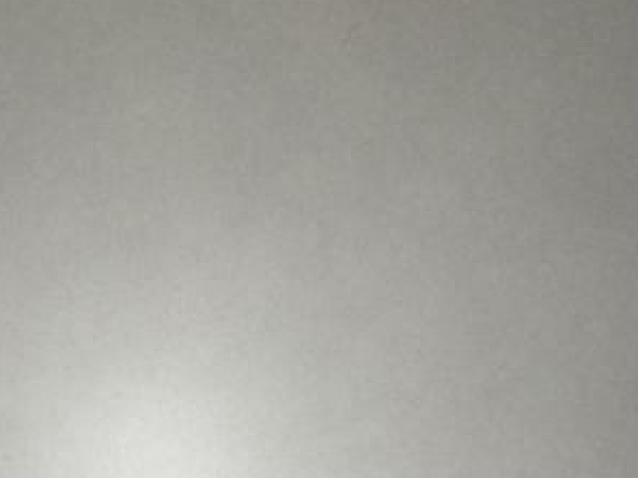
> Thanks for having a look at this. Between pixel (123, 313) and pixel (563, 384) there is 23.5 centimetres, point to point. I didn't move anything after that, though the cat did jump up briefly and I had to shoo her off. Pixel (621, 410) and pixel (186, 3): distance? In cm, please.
30.7 centimetres
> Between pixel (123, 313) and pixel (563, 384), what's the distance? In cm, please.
23.5 centimetres
